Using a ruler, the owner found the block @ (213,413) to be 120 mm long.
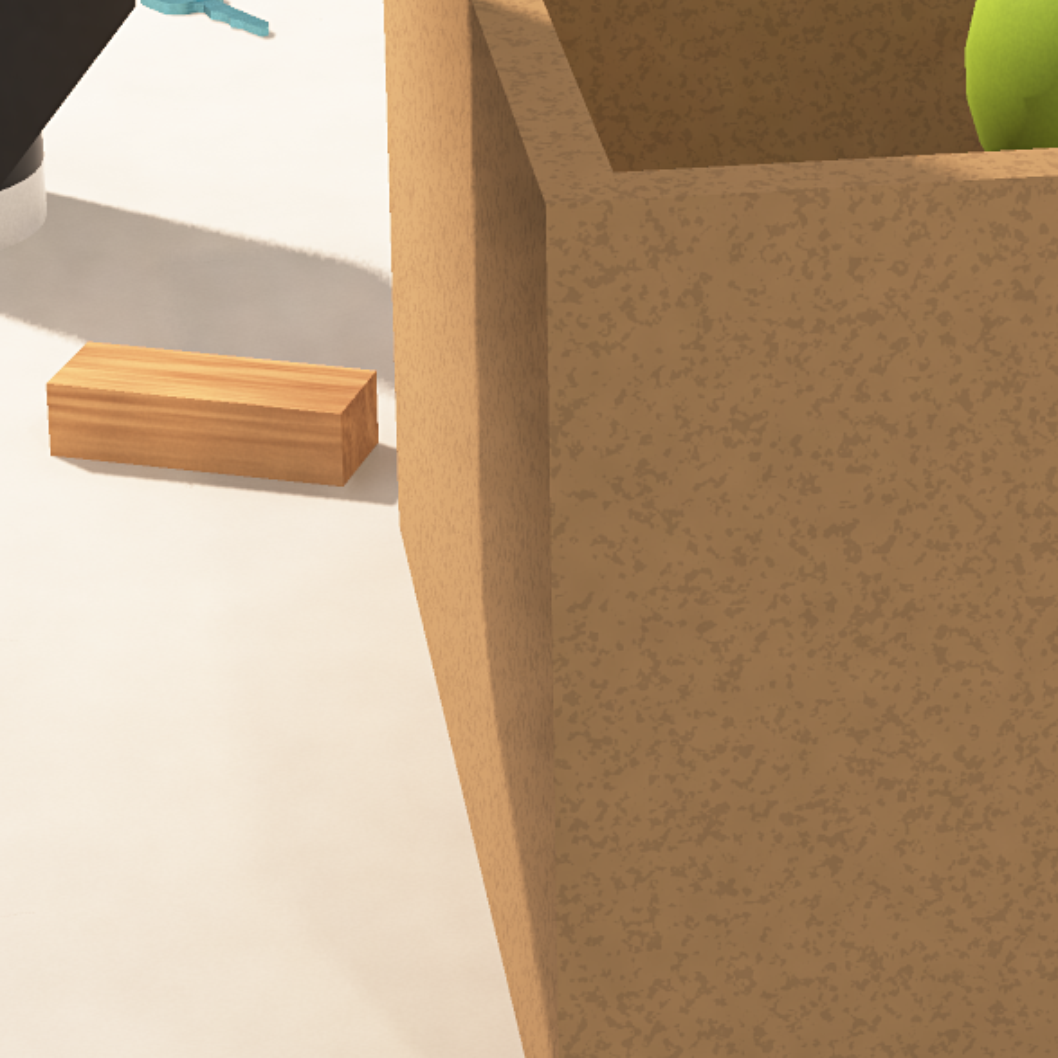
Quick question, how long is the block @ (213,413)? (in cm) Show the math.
Physical size = 12.0 cm (given)
No estimate is needed, so the answer is 12.0 cm.
